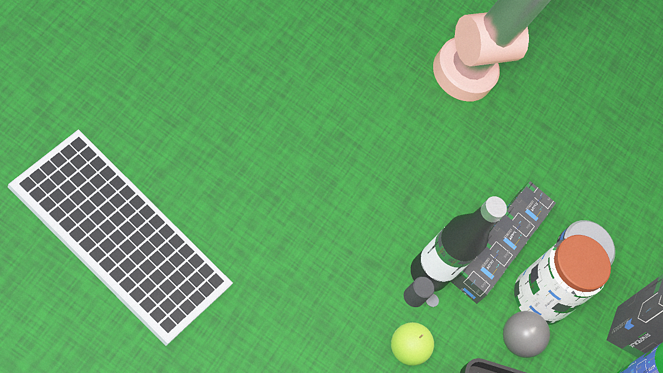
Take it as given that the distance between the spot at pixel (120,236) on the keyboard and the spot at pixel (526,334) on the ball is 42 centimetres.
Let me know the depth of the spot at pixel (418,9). approximately 169 centimetres
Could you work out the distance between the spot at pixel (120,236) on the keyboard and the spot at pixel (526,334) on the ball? 42 centimetres
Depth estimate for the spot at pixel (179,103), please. approximately 153 centimetres
